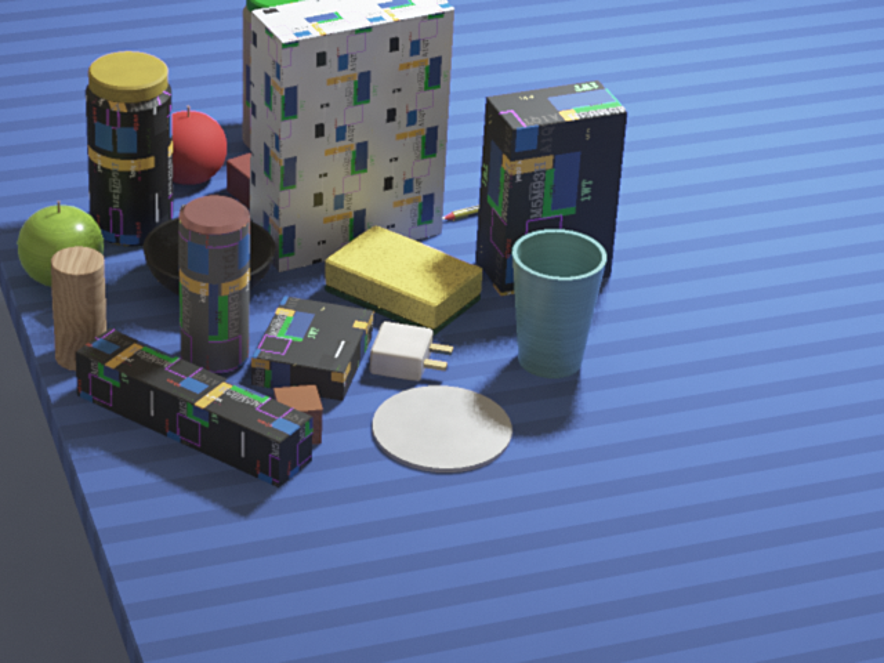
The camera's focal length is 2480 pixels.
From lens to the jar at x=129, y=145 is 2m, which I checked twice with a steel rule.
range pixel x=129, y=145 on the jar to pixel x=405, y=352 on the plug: 0.29m
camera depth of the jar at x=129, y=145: 2m
